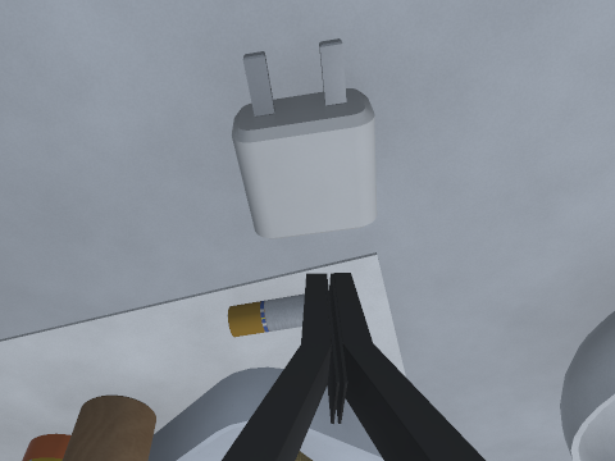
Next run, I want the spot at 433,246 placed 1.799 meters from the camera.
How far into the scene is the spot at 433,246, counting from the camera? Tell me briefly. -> About 0.196 meters from the camera.
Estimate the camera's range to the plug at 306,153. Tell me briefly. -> Roughly 0.134 meters.
